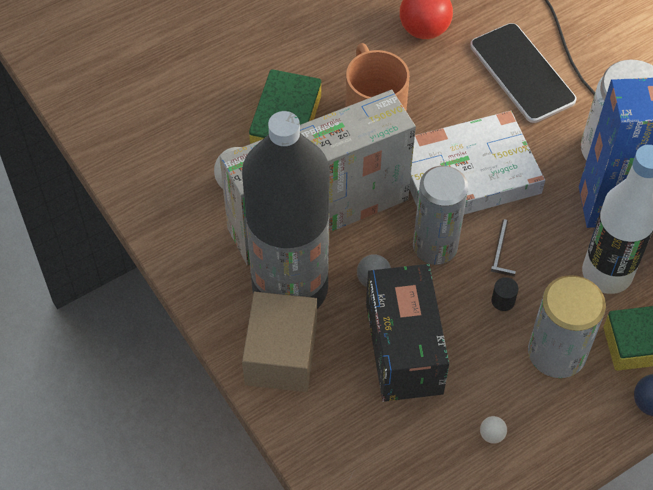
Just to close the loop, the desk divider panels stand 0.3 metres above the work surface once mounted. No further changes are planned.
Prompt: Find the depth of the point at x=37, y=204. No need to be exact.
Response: 2.3 metres or so.

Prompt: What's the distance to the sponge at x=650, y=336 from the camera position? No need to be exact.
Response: About 1.4 metres.

